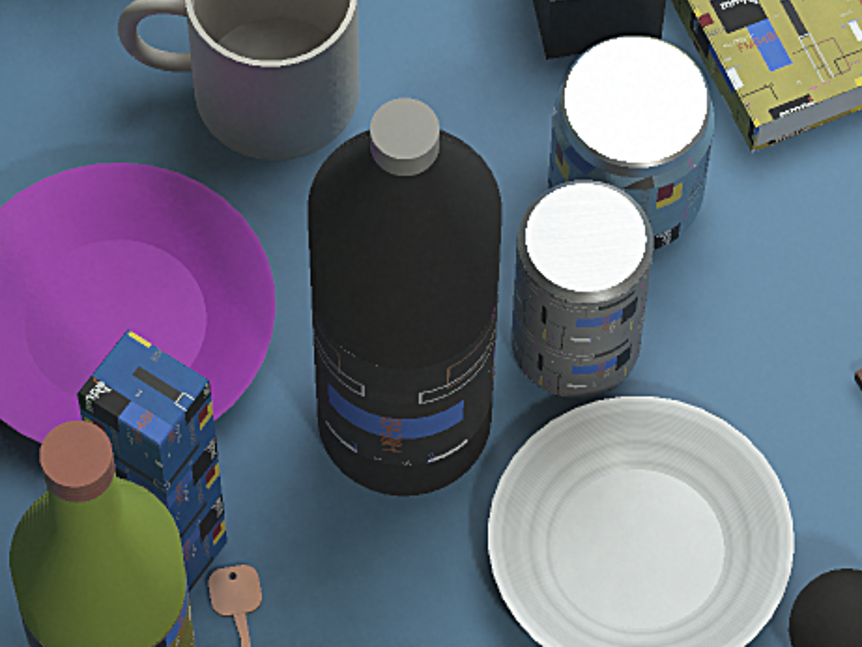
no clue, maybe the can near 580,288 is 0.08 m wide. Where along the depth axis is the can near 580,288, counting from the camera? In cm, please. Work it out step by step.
True size ≈ 6.4 cm
Endpoints: (515, 281), (645, 297)
Size in the image = √((645 − 515)² + (297 − 281)²) = 131 px
Focal length ≈ 3840 px
Depth = focal length × true size / size in the image = 3840 × 6.4 / 131 = 187.6 cm
